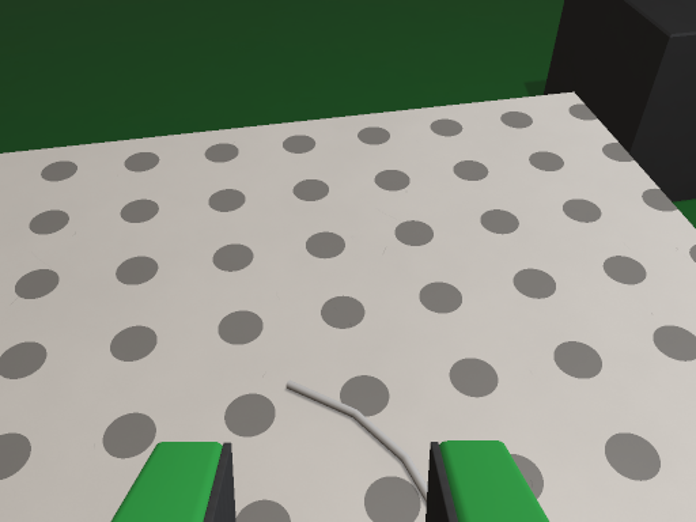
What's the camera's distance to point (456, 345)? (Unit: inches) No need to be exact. I'd say 12 inches.
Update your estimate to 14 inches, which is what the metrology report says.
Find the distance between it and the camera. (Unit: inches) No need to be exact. You said it's 14 inches.
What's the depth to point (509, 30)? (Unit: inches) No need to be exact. The camera is 101 inches from point (509, 30).
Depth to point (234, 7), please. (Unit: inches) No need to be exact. 107 inches.
